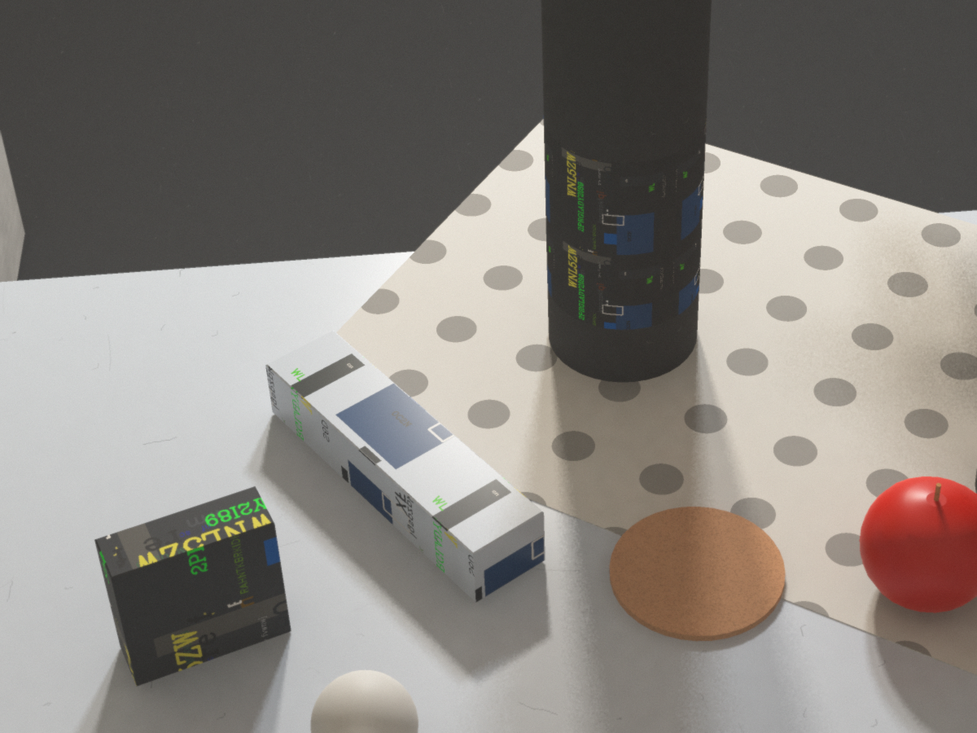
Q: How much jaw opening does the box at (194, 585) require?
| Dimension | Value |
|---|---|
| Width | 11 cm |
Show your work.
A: True size = 11.0 cm (as stated)
So the width is 11.0 cm.
